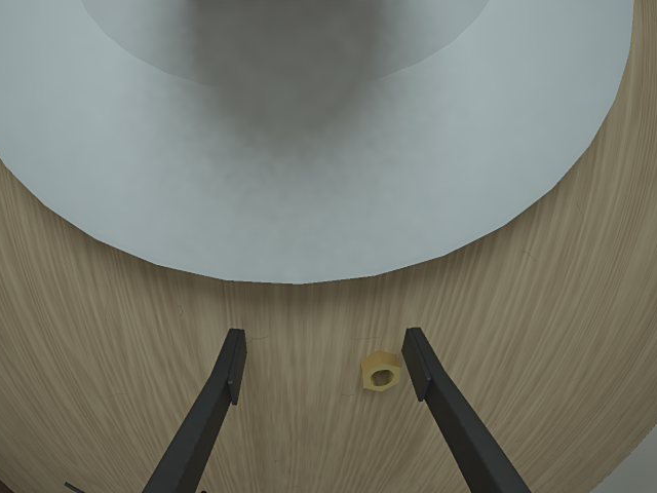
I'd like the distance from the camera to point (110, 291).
Approximately 0.118m.
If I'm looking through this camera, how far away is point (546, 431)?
Approximately 0.199m.
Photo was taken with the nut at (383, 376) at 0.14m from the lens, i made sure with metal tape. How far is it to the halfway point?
0.07m.
